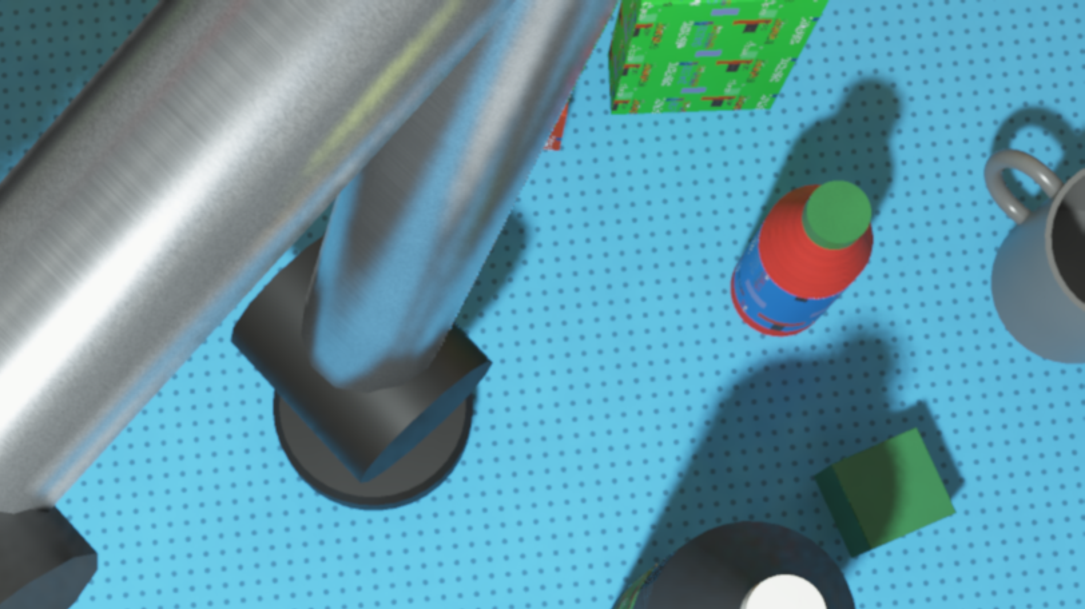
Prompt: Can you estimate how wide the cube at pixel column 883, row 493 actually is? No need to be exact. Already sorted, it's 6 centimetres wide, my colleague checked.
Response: The answer is 6 centimetres.

